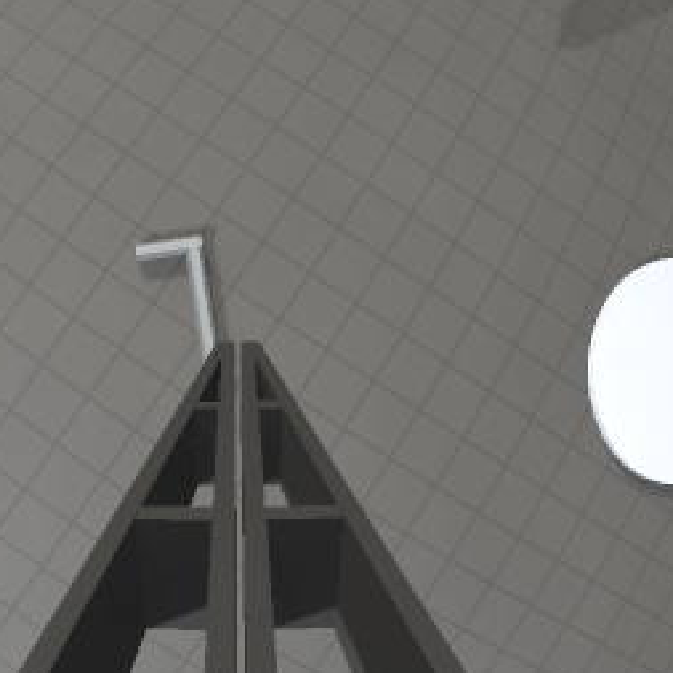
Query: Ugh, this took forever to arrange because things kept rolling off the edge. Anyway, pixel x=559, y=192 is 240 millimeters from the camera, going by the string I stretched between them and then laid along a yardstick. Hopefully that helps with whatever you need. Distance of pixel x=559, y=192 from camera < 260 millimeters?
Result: Yes.
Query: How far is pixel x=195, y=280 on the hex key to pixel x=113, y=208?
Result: 35 millimeters.
